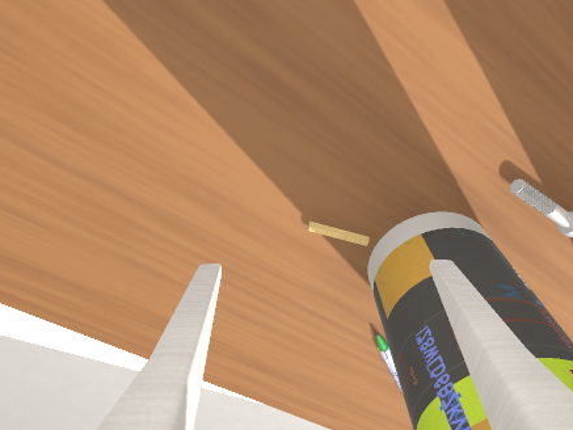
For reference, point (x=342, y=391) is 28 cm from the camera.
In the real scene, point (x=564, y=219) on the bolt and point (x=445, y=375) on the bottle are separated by 11.5 cm, point to point.
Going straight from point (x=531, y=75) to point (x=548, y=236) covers 9.3 cm.
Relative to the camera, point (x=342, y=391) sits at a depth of 28 cm.
